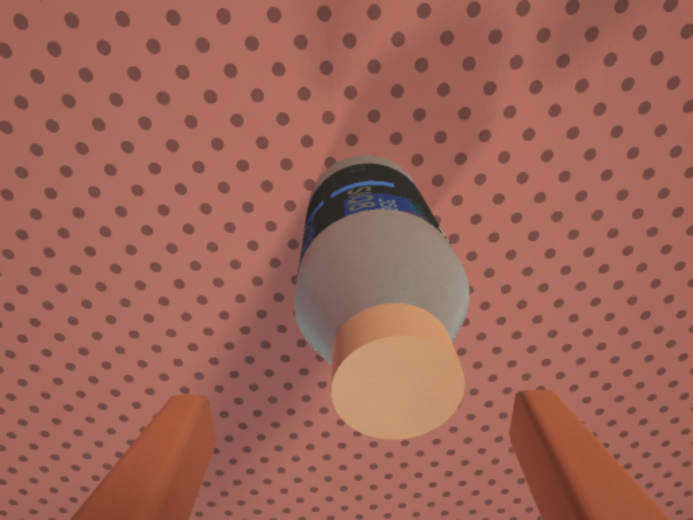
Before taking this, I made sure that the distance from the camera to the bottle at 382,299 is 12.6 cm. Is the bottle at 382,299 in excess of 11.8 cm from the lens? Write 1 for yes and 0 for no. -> 1
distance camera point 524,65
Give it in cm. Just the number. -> 21.2
